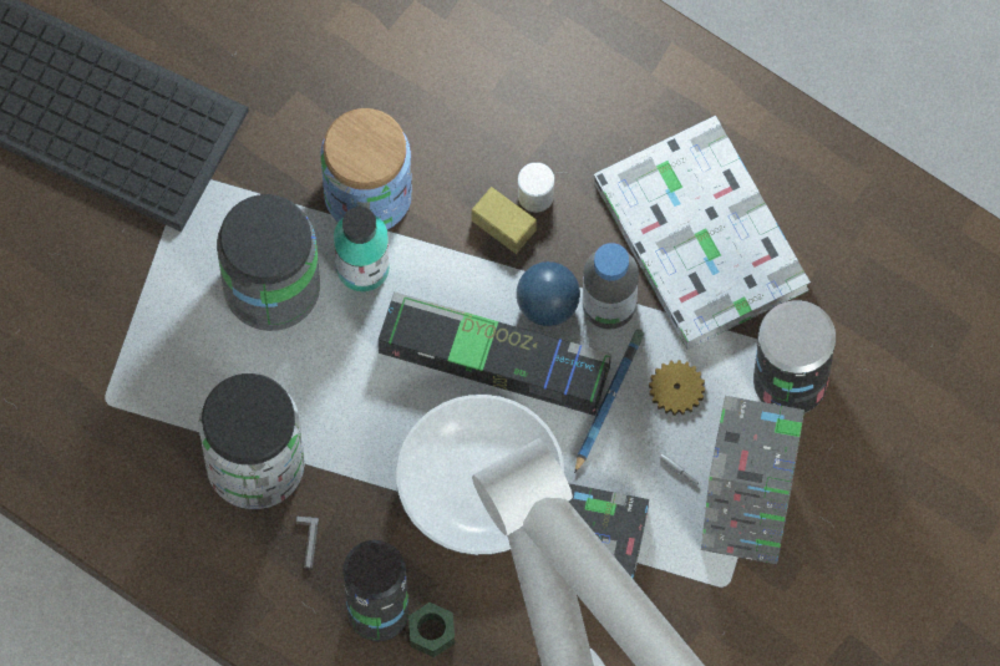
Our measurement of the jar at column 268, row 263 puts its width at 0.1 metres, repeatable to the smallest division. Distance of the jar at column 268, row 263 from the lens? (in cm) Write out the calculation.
Actual span = 10.0 cm, as given
Edge pixels: (220, 268), (316, 257)
Span in the image = sqrt((316 - 220)^2 + (268 - 257)^2) = 97 px
Focal length: about 5060 px
Depth = focal length * actual span / span in the image = 5060 * 10.0 / 97 = 521.6 cm
